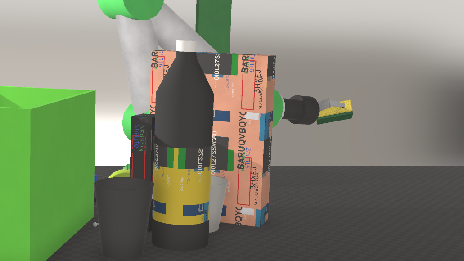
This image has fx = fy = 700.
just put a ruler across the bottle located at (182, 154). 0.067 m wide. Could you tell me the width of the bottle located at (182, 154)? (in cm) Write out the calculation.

True size = 6.7 cm, as given
So the width is 6.7 cm.
